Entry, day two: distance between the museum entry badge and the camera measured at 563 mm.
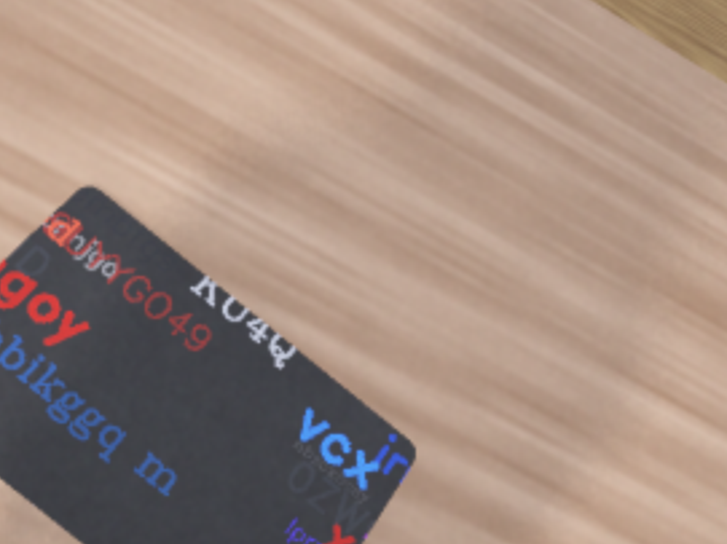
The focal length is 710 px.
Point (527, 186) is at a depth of 182 mm.
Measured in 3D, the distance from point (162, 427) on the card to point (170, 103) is 71 mm.
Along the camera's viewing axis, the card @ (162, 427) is 125 mm out.
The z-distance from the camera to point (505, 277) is 169 mm.
